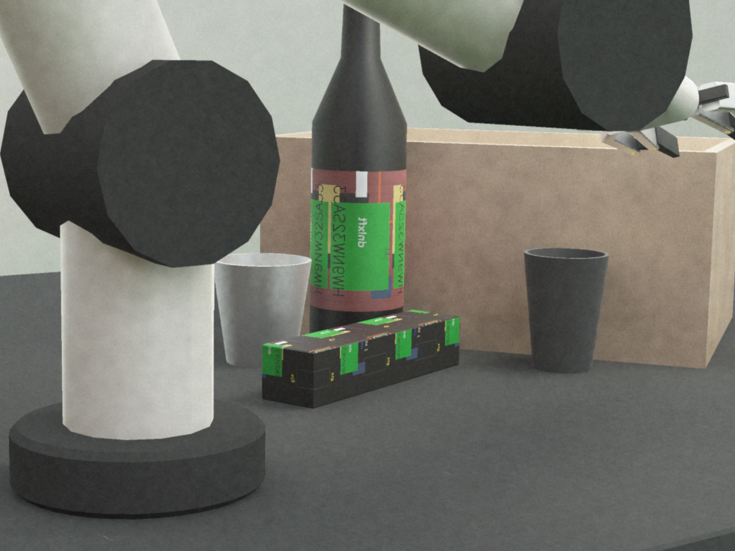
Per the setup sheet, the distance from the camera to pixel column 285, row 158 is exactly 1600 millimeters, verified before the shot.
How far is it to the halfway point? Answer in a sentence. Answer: Going by the figure you gave, it's 800 millimeters.
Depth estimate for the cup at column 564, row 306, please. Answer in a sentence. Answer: It's 1428 millimeters away.
